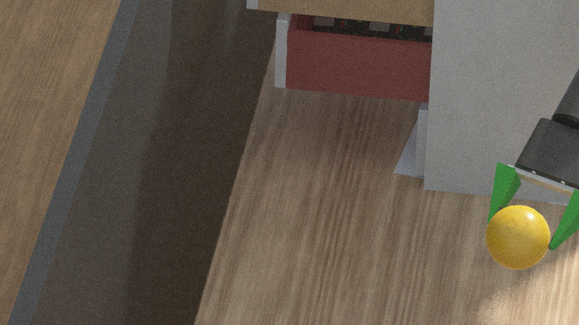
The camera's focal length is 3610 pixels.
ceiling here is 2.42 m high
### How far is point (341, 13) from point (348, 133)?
Around 0.23 m, point to point.

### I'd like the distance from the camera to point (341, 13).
That's 3.91 m.

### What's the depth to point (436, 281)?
3.89 m or so.

